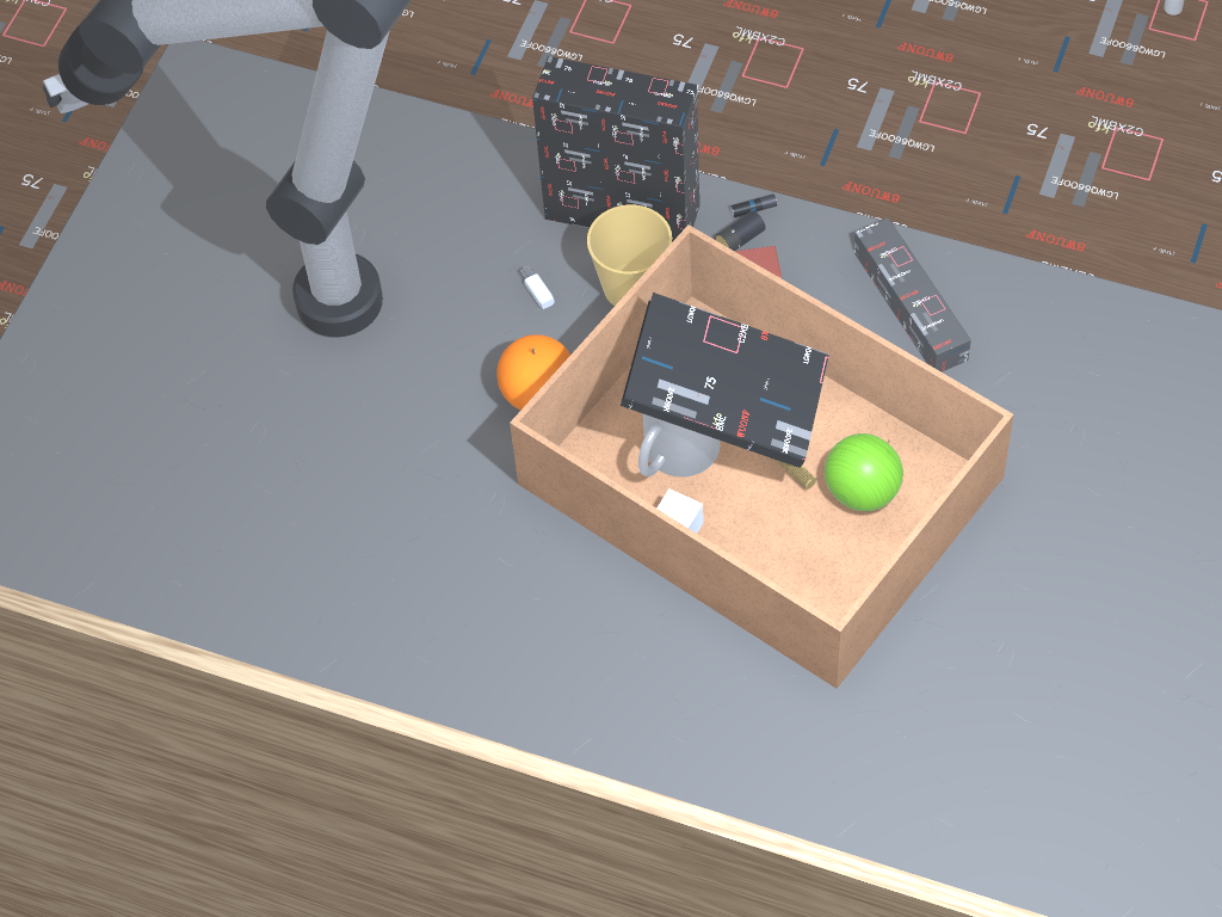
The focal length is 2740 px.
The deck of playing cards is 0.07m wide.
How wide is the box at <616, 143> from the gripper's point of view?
0.17m
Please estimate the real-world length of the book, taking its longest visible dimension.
0.19m
